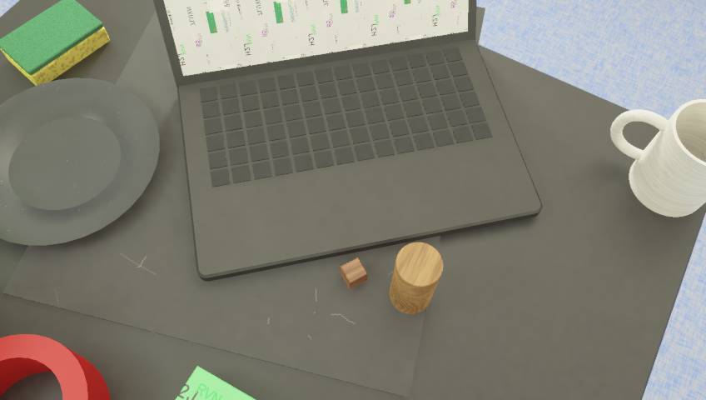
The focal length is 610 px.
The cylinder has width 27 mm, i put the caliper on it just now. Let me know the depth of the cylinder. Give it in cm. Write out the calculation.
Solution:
Actual size ~ 2.7 cm, as given
Opposite edges: (394, 271), (436, 285)
Apparent size = sqrt((436 - 394)**2 + (285 - 271)**2) = 44 px
Depth = focal length * actual size / apparent size = 610 * 2.7 / 44 = 37.4 cm
